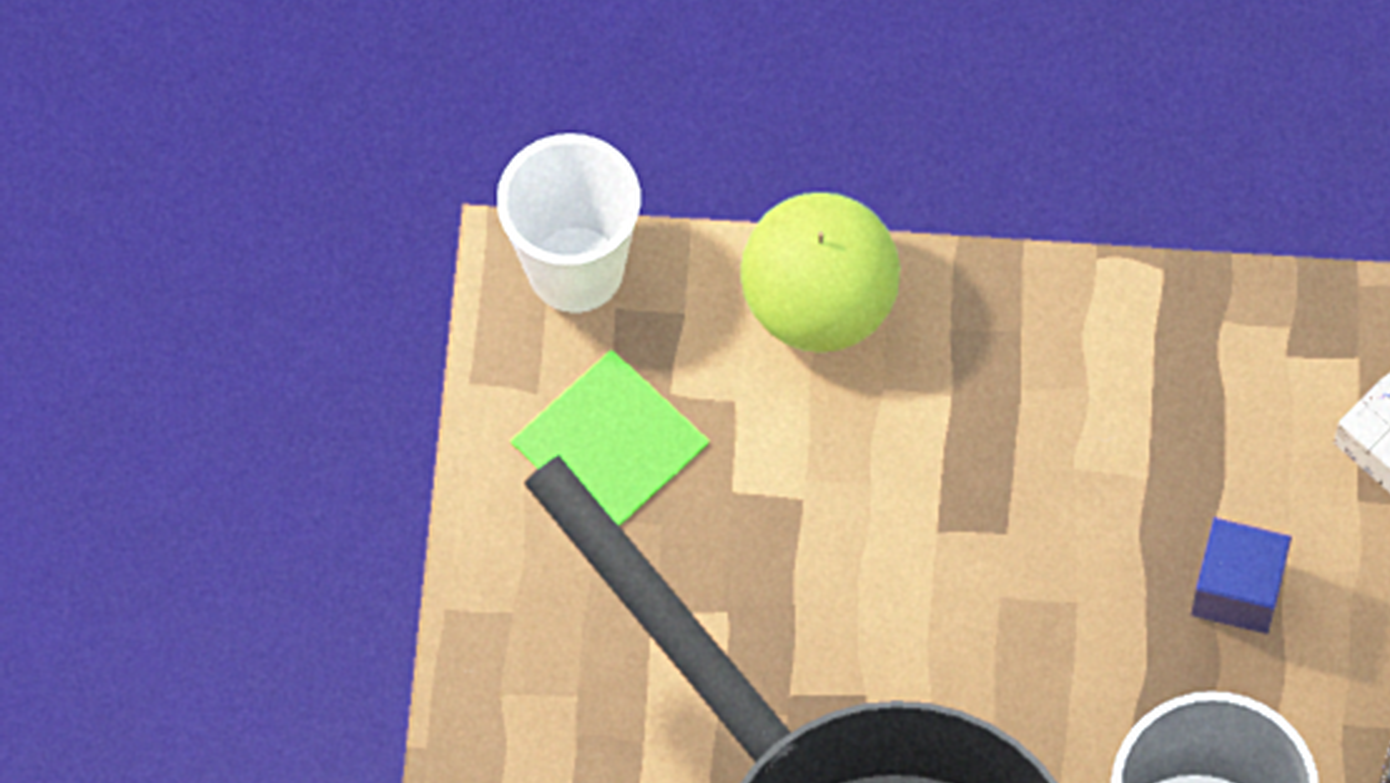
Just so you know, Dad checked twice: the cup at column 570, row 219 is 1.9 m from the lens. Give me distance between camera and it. 1.9 m.
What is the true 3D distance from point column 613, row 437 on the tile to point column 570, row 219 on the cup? About 0.1 m.
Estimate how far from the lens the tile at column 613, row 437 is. About 1.9 m.
